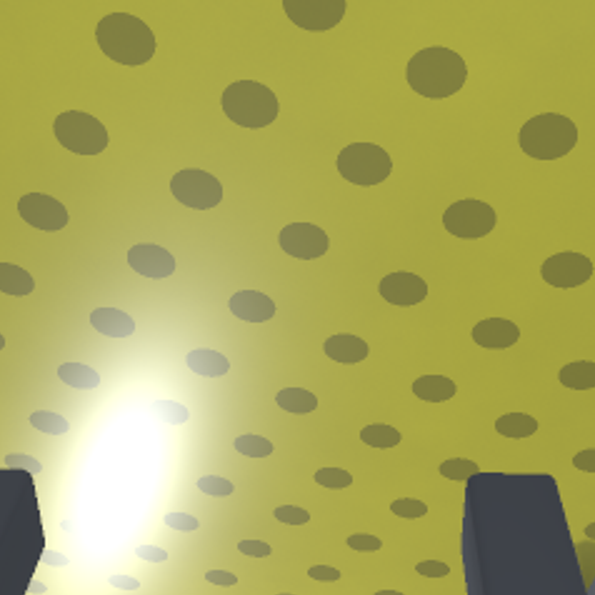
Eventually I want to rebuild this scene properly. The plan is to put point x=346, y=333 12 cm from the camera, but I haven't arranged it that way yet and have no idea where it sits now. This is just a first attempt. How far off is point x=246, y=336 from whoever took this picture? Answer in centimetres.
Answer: 24.6
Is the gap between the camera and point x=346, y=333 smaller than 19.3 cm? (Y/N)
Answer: N
